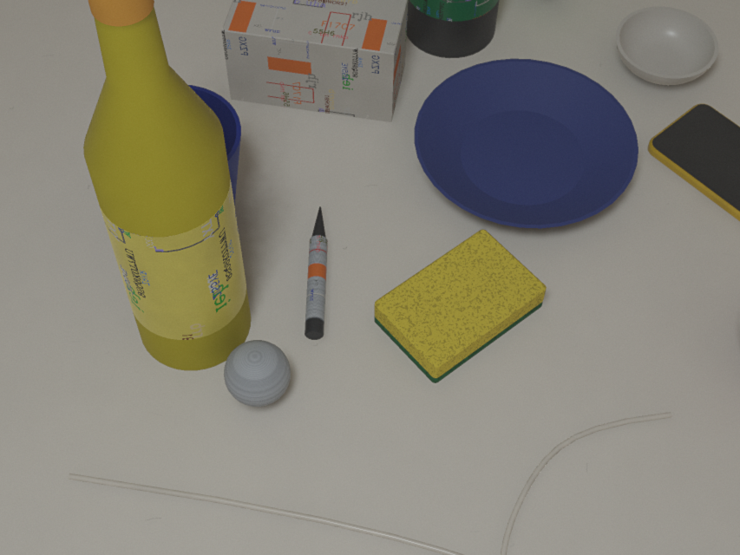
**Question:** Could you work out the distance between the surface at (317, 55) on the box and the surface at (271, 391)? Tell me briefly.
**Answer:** 26.5 centimetres or so.

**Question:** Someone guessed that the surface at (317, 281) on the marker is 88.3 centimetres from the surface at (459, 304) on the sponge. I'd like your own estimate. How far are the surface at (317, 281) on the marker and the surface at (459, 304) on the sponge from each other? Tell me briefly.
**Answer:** Around 10 centimetres, point to point.

